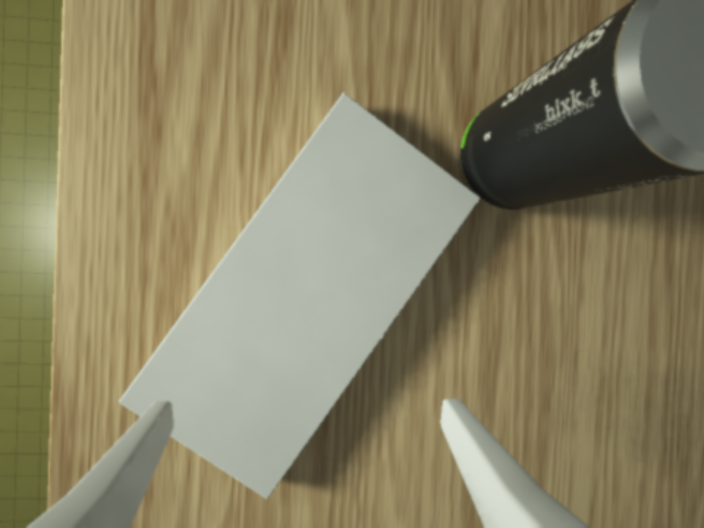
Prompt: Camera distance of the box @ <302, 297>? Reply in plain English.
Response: The scene depth at the box @ <302, 297> is 0.217 m.

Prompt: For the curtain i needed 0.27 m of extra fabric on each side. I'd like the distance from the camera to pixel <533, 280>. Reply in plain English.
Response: Pixel <533, 280> sits 0.261 m from the camera.

